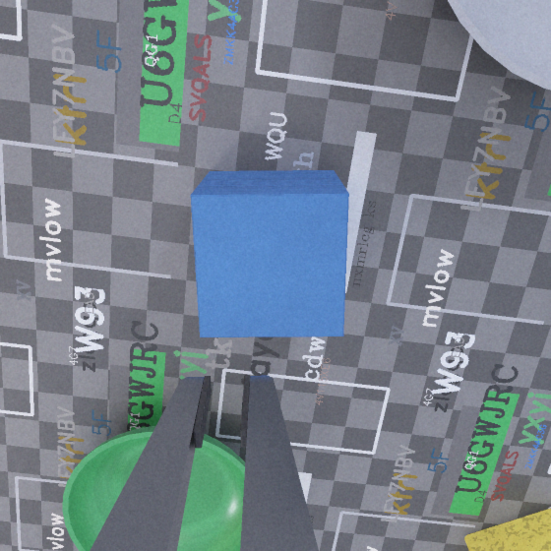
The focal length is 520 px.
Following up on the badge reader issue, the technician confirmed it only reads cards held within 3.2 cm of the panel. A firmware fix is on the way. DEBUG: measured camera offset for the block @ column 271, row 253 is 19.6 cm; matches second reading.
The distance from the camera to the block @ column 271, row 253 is 19.6 cm.
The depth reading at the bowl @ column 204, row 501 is 30.4 cm.
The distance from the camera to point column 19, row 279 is 26.2 cm.
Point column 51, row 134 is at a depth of 23.7 cm.
